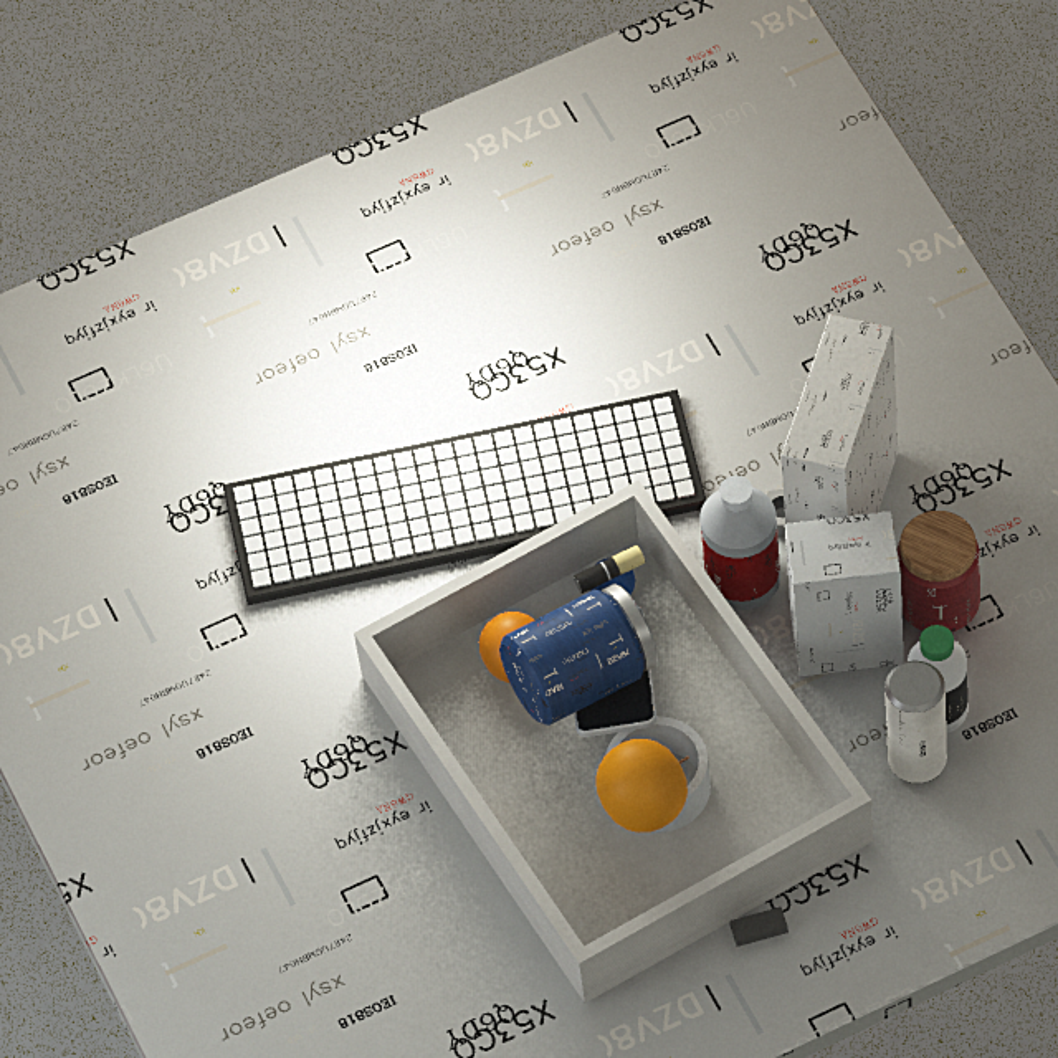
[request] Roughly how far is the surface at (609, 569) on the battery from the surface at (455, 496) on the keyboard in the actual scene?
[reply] About 0.19 m apart.
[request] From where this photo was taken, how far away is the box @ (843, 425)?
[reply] Around 5.03 m.
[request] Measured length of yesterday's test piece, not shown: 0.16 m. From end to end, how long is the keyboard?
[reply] About 0.43 m, I think.
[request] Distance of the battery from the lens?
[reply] It's about 5.13 m away.
